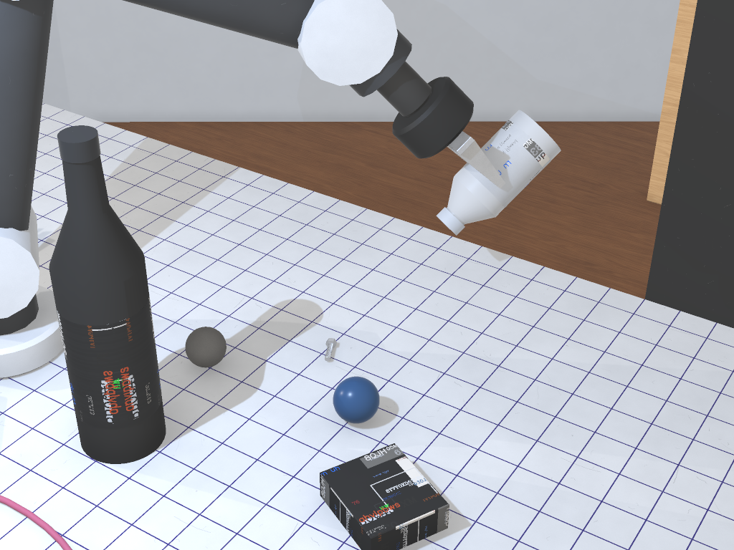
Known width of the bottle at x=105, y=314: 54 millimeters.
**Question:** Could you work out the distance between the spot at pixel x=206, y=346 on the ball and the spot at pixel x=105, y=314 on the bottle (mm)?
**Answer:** 138

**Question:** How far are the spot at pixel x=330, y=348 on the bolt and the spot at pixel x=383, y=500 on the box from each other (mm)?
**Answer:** 172

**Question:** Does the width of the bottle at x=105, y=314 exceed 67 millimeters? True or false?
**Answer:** False.

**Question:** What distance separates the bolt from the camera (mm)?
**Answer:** 803

